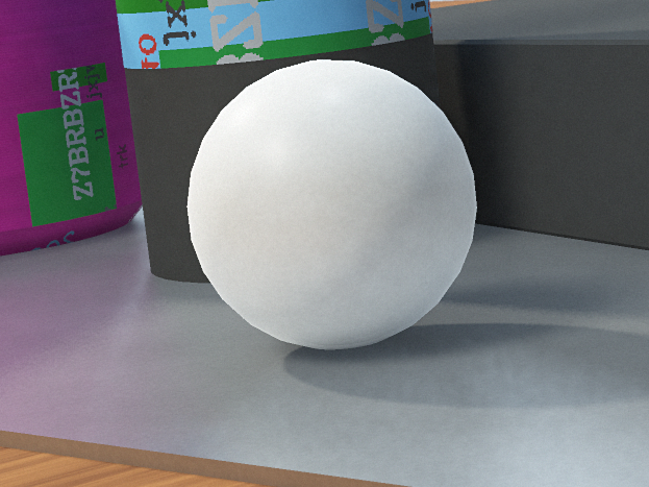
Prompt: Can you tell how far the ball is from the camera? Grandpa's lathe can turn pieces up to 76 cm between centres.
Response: roughly 26.8 cm

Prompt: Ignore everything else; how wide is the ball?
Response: roughly 4.1 cm

